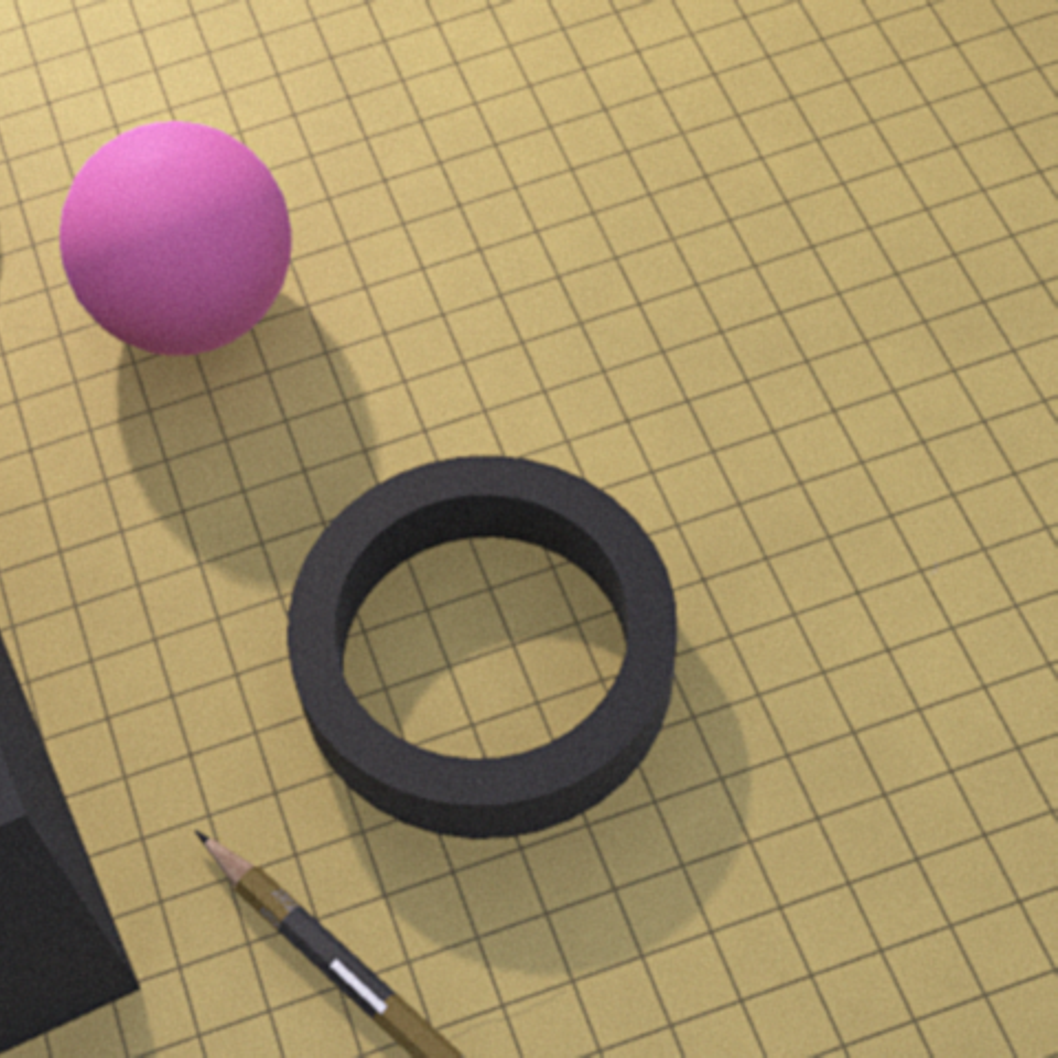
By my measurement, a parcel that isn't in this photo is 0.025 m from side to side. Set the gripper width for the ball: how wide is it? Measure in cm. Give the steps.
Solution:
Depth ≈ 56.0 cm
Endpoints: (93, 155), (258, 320)
Size in the image = sqrt((258 - 93)^2 + (320 - 155)^2) = 233 px
Focal length ≈ 2000 px
True size = depth * size in the image / focal length = 56.0 * 233 / 2000 = 6.5 cm
